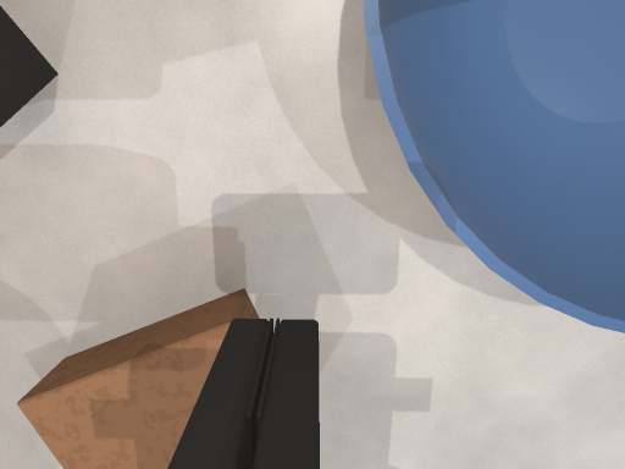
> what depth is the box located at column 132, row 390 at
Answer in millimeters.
Approximately 133 mm.
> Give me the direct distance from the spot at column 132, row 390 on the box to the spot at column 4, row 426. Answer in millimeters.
Just about 89 mm.
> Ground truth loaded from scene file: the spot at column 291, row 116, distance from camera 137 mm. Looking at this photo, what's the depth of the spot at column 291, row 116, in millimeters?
You said it's 137 mm.
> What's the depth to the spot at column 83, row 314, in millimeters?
Depth: 158 mm.
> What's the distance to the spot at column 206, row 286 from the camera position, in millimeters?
155 mm.
